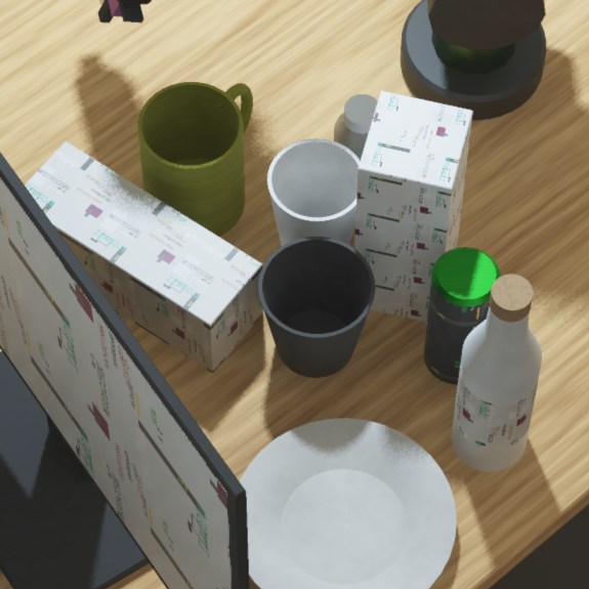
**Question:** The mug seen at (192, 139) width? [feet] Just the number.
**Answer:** 0.3

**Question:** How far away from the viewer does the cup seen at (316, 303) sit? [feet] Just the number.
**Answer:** 6.5

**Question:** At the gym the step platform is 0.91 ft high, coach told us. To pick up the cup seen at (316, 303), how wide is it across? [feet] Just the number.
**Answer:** 0.3

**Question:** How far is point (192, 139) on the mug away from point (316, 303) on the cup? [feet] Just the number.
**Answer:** 0.6

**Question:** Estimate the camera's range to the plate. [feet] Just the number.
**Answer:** 6.2

